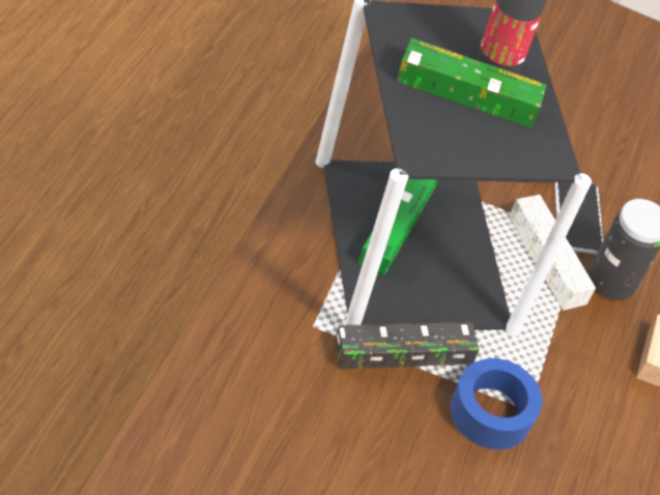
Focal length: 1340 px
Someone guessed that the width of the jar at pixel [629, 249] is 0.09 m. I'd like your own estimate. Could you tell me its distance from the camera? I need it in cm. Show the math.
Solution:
Real size ~ 7.6 cm
Edges: (605, 237), (651, 261)
Apparent size = sqrt((651 - 605)**2 + (261 - 237)**2) = 52 px
Distance from the camera = focal length * real size / apparent size = 1340 * 7.6 / 52 = 195.8 cm
